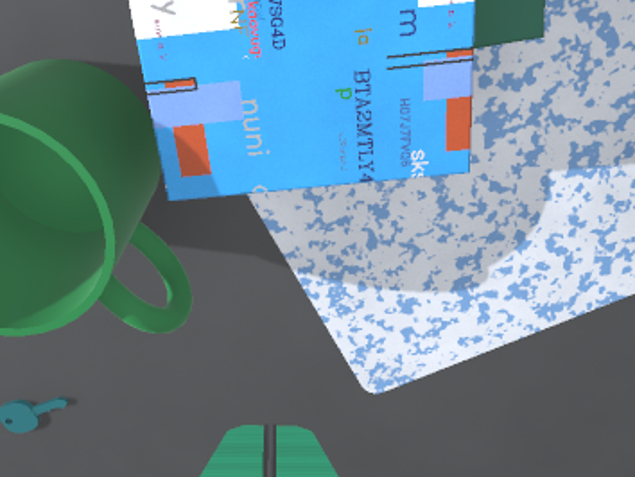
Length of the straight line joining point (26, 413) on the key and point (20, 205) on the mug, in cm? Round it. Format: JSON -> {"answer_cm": 12}
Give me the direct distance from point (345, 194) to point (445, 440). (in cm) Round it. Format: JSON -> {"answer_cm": 16}
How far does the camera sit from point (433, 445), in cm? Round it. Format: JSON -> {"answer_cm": 34}
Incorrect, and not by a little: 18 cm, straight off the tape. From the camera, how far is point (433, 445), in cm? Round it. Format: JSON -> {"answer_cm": 18}
